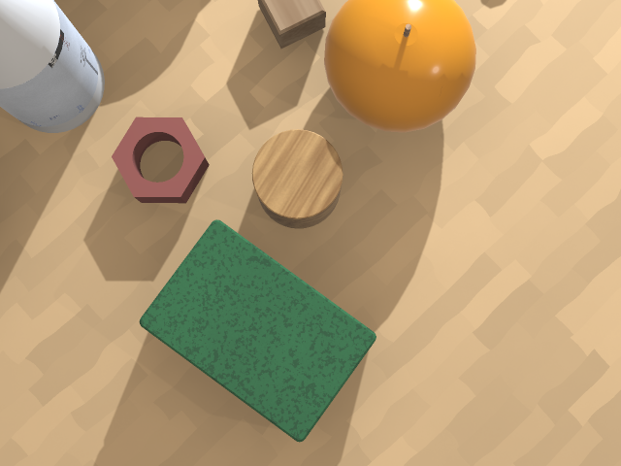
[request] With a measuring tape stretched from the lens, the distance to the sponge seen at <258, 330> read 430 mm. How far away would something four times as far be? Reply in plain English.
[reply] That would be 1720 mm.
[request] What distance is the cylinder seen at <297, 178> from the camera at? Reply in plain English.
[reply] The cylinder seen at <297, 178> is at a depth of 433 mm.
